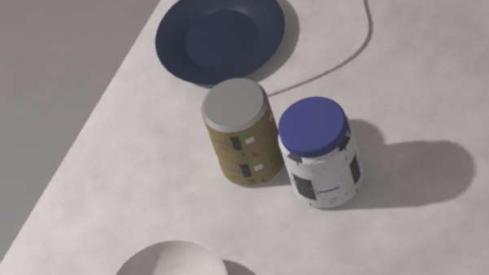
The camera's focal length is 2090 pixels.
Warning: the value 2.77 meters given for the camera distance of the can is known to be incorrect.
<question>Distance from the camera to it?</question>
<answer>2.26 meters.</answer>
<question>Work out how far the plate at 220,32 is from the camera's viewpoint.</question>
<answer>2.49 meters.</answer>
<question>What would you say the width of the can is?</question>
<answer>0.07 meters.</answer>
